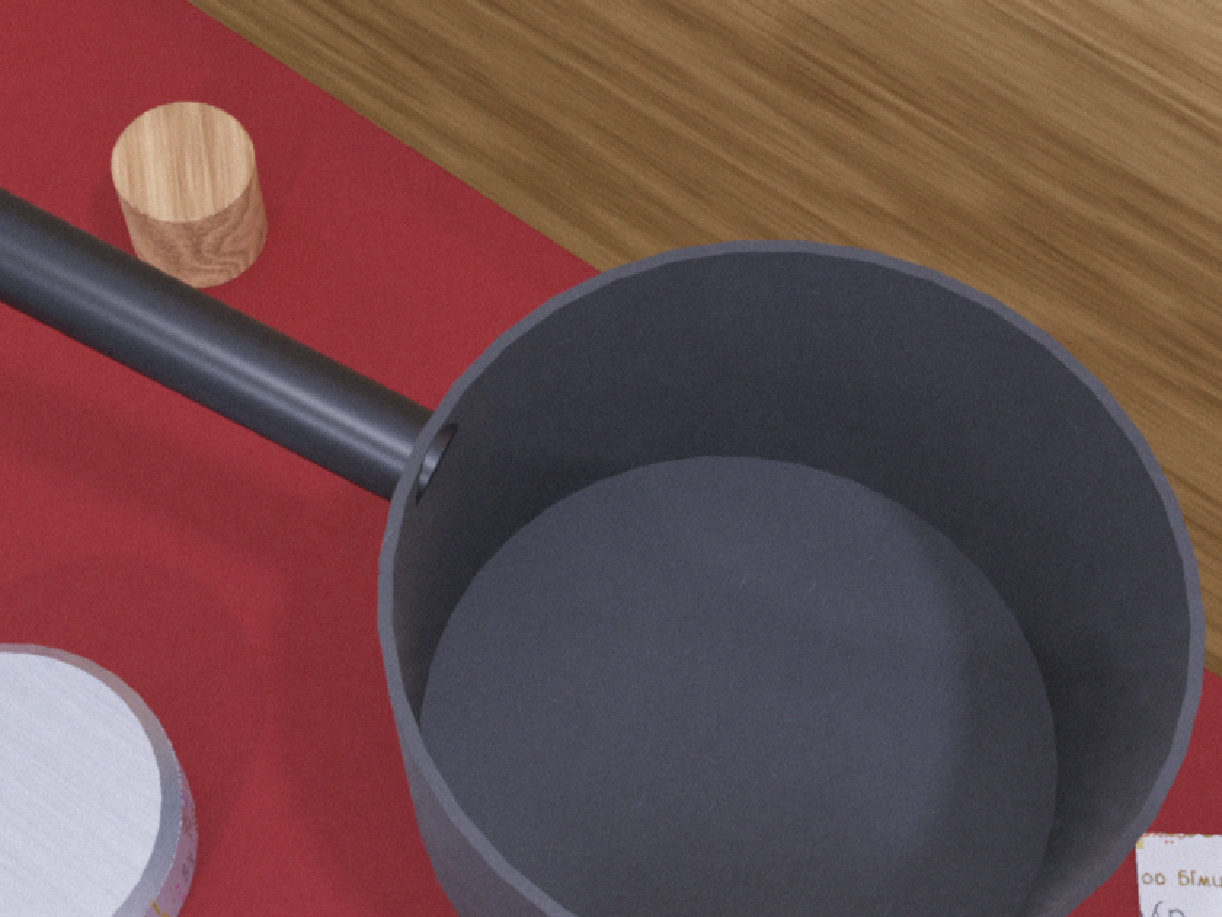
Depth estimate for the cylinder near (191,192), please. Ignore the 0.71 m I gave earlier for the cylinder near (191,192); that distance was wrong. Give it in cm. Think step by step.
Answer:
Actual size: about 3.6 cm
Opposite edges: (124, 211), (258, 177)
Size in the image = sqrt((258 - 124)^2 + (211 - 177)^2) = 138 px
Focal length: about 1970 px
Depth = focal length * actual size / size in the image = 1970 * 3.6 / 138 = 51.4 cm
